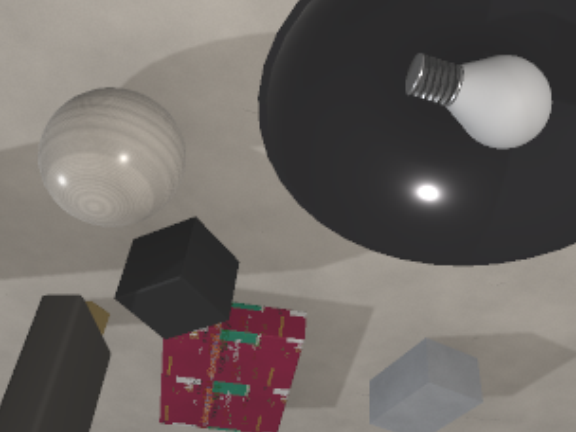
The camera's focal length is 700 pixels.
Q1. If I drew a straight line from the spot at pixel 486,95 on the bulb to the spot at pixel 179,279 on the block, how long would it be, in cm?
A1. 16.6 centimetres.

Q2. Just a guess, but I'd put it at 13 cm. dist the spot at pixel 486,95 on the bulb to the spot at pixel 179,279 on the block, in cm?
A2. 16.6 centimetres.

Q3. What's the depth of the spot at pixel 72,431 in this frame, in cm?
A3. 11.4 centimetres.

